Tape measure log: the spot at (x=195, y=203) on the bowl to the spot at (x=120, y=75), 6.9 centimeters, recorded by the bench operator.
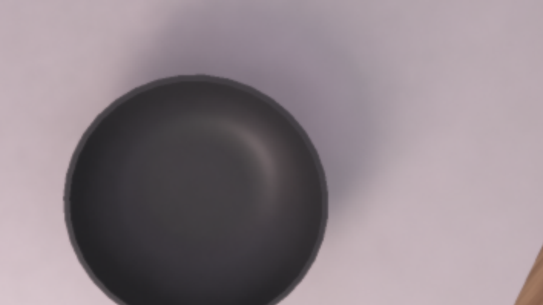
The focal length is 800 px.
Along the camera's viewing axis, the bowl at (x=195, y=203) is 37.9 centimeters out.
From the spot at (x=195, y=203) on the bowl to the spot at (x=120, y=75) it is 6.9 centimeters.
